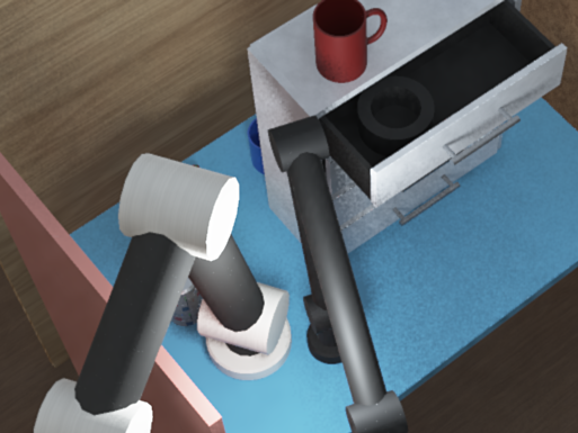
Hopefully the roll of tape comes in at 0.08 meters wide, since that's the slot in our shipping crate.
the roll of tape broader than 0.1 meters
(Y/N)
Y
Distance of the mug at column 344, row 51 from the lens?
It's roughly 1.94 meters from the lens.
